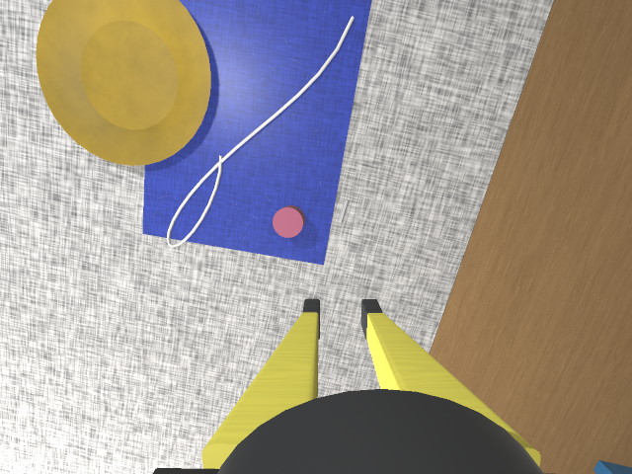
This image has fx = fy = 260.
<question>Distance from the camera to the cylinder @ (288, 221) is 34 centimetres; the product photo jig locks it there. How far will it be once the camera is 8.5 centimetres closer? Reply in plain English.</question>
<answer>That comes to 25.5 centimetres.</answer>
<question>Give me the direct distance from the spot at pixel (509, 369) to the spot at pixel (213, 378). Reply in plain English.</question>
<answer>Going straight from the spot at pixel (509, 369) to the spot at pixel (213, 378) covers 142 centimetres.</answer>
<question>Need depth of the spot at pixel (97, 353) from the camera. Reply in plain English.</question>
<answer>The range from the camera to the spot at pixel (97, 353) is 43.2 centimetres.</answer>
